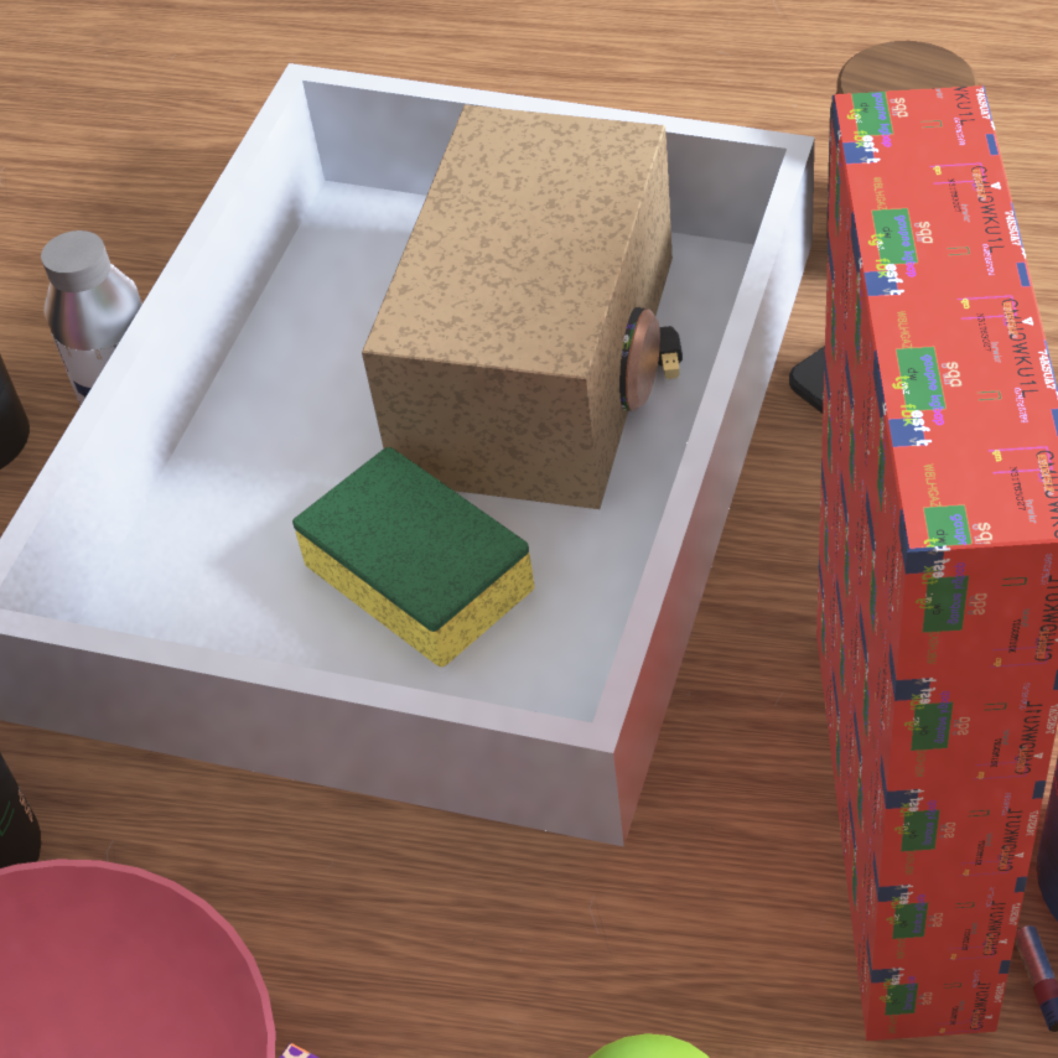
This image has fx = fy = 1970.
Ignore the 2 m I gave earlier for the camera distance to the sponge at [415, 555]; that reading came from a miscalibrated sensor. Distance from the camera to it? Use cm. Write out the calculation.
Physical span ≈ 10.4 cm
Endpoints: (331, 489), (500, 617)
Span in pixels = √((500 − 331)² + (617 − 489)²) = 212 px
Depth = focal length × physical span ÷ span in pixels = 1970 × 10.4 ÷ 212 = 96.6 cm
